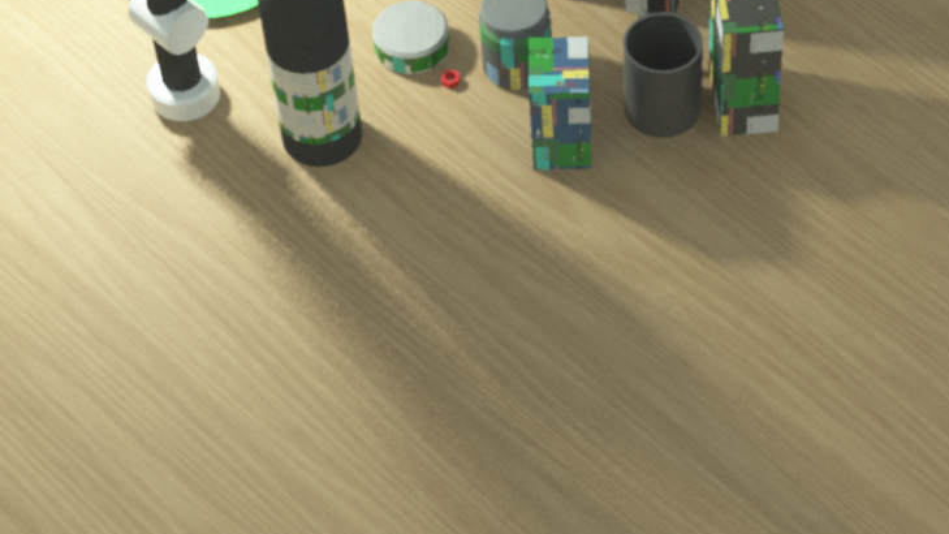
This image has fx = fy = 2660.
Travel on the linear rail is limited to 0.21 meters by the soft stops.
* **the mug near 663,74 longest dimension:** 0.13 meters
